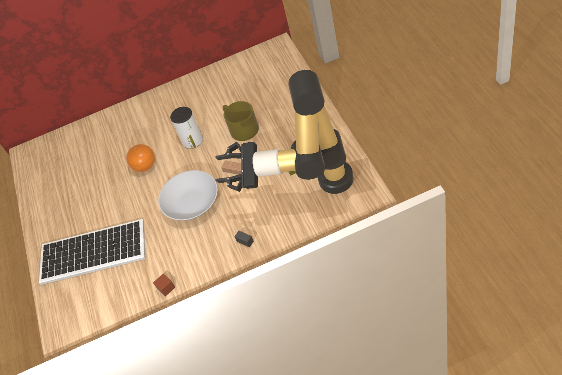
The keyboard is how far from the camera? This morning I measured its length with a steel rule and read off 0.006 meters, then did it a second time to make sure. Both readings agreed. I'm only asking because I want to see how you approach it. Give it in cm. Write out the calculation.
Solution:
0.006 meters can't be right, so I'll go by the picture.
Actual span ≈ 30.2 cm
Edge pixels: (40, 264), (144, 238)
Apparent span = sqrt((144 - 40)^2 + (264 - 238)^2) = 107 px
Focal length ≈ 680 px
Distance = focal length * actual span / apparent span = 680 * 30.2 / 107 = 191.9 cm
